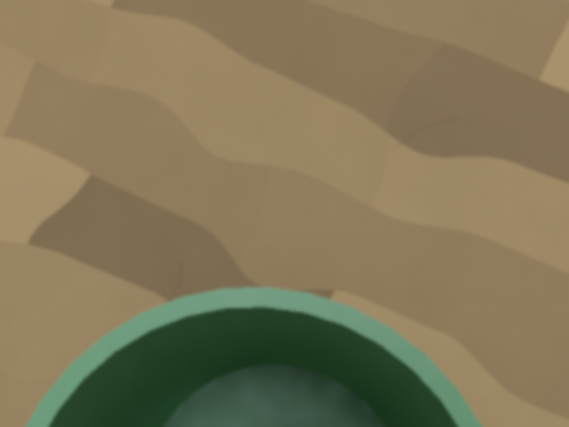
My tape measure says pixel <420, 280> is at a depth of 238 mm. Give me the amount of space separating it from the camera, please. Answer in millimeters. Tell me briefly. 238 mm from the camera.
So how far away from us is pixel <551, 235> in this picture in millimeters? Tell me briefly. 240 mm.
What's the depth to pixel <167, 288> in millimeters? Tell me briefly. The depth is 239 mm.
